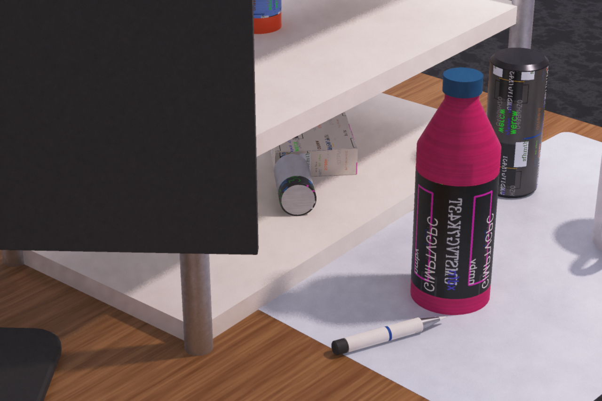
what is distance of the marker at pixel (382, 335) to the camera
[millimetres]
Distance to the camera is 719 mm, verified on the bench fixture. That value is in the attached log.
719 mm
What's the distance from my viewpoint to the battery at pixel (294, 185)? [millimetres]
824 mm
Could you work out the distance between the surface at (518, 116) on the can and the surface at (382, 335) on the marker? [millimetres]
216 mm
